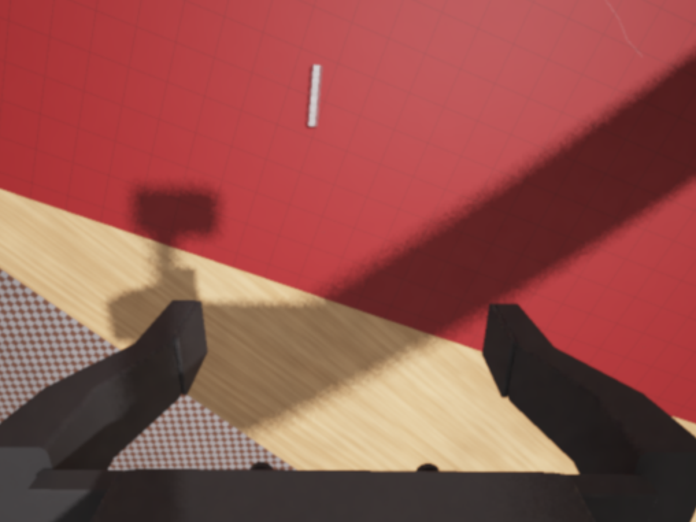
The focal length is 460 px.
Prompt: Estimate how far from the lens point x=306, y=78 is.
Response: approx. 24.2 centimetres

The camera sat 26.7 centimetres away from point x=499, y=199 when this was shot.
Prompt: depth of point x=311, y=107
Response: approx. 24.3 centimetres

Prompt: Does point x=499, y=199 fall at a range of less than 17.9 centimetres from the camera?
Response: no

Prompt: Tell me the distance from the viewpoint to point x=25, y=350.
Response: approx. 141.2 centimetres

